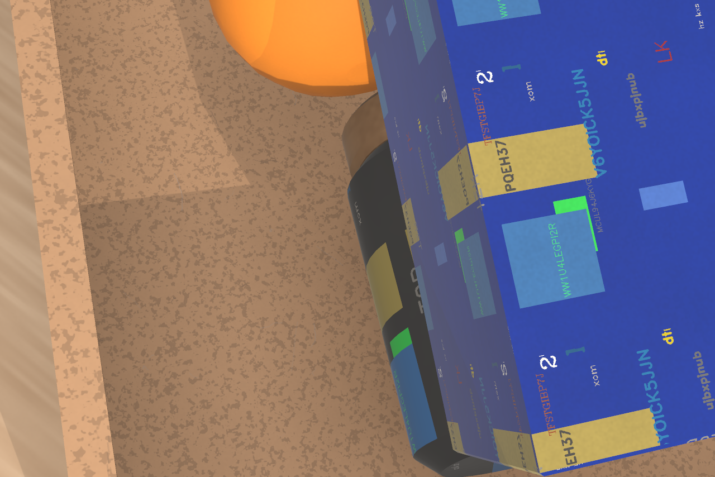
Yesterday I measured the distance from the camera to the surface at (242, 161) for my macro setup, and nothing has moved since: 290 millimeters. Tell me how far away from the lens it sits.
Depth: 290 millimeters.

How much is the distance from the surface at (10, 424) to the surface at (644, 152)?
170 millimeters

